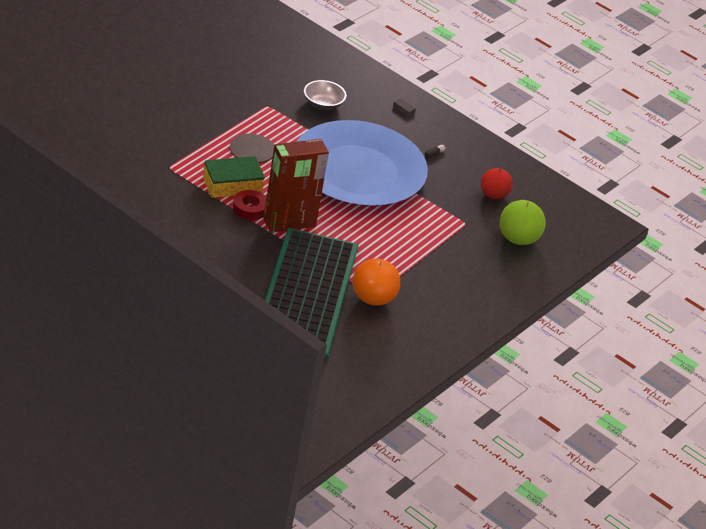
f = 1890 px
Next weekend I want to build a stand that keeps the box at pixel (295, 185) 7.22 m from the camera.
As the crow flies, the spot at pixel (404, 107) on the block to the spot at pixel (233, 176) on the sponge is 0.46 m.
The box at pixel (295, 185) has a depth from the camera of 3.33 m.
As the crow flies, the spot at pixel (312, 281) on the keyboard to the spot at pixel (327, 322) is 0.1 m.
